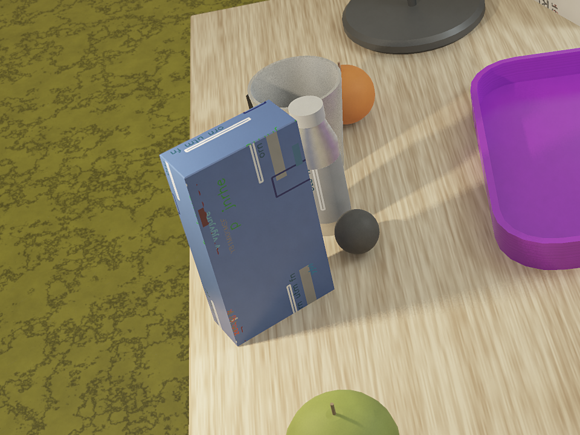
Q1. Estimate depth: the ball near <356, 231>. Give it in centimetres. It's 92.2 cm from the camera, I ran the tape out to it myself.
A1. 92.2 cm

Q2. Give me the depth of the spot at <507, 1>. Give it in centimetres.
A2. about 123.4 cm

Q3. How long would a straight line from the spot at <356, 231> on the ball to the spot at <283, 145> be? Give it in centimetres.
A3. about 14.3 cm

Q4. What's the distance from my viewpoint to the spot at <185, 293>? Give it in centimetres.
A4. about 204.7 cm

